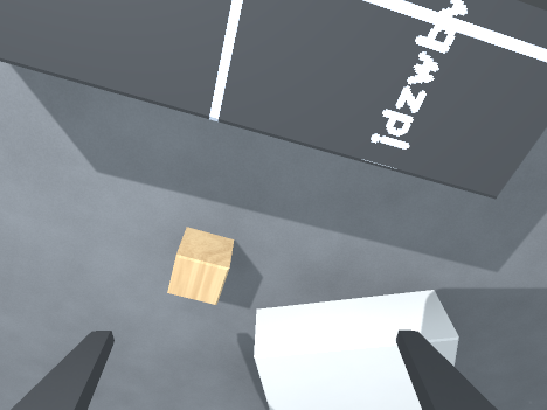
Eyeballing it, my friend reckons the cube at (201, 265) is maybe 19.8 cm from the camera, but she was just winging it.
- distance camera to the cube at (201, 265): 15.4 cm
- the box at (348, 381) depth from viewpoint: 17.8 cm
